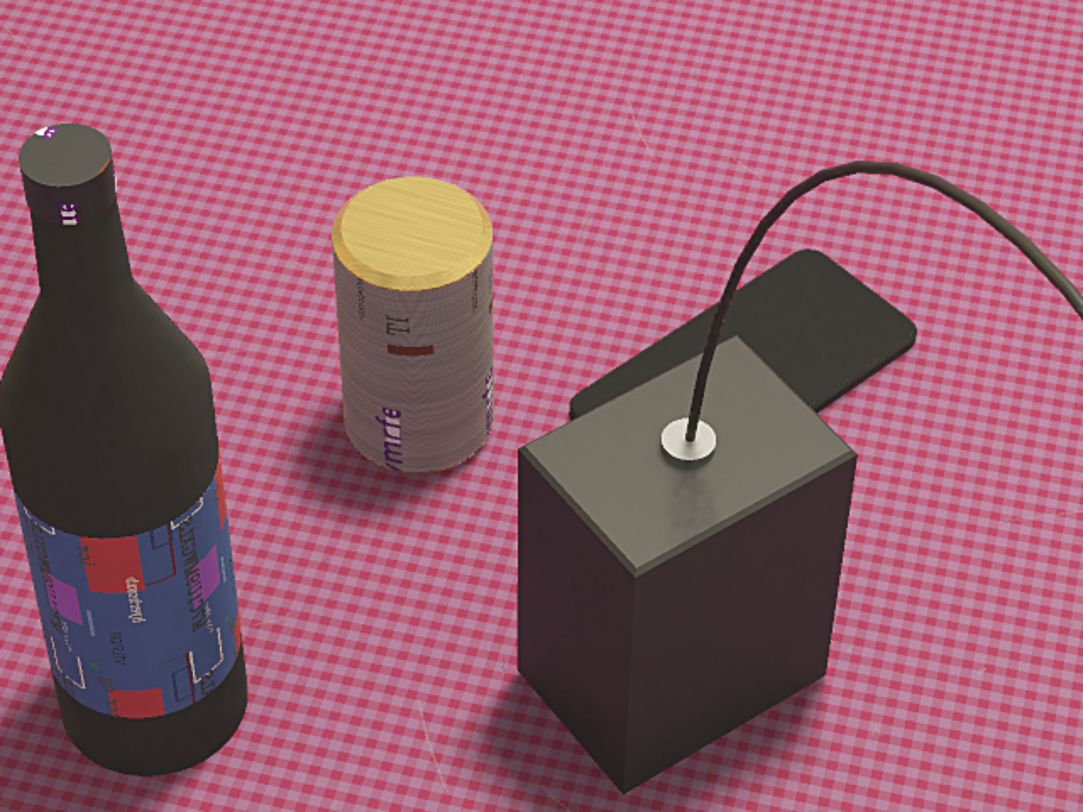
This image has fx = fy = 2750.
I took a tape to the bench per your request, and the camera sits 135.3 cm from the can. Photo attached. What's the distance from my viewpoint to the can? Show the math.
Distance from the camera ~ 135.3 cm (your figure)
Answer: 135.3 cm
